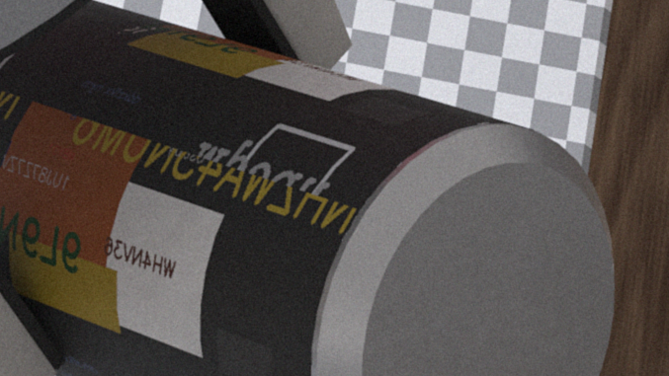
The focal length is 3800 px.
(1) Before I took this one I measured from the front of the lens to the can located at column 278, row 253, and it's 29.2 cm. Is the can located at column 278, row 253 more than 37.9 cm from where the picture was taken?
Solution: no
